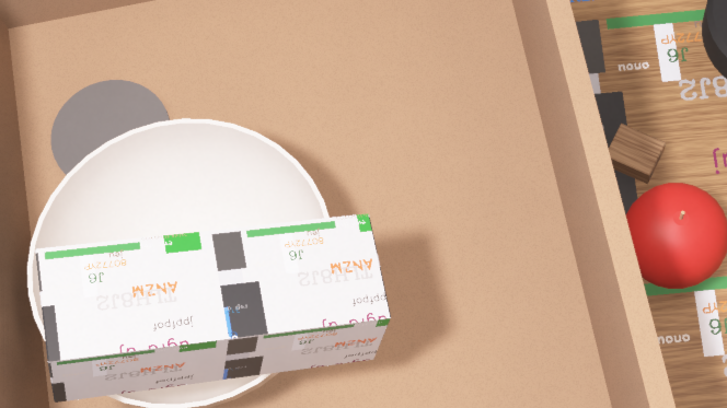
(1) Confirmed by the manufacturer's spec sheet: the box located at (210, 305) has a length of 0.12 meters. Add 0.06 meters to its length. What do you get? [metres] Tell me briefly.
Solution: Going by the figure you gave, it's 0.18 meters.
